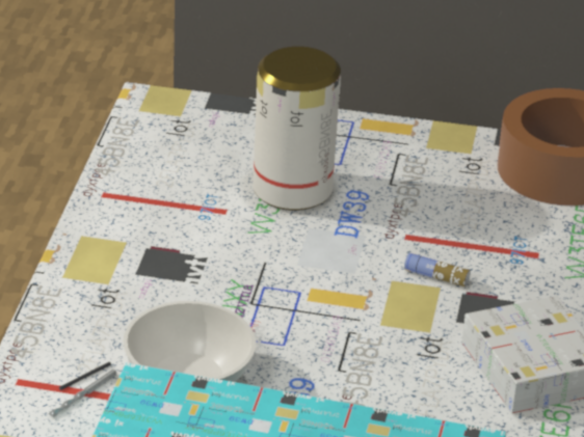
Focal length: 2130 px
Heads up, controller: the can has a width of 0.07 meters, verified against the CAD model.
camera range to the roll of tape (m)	1.88
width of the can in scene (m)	0.07
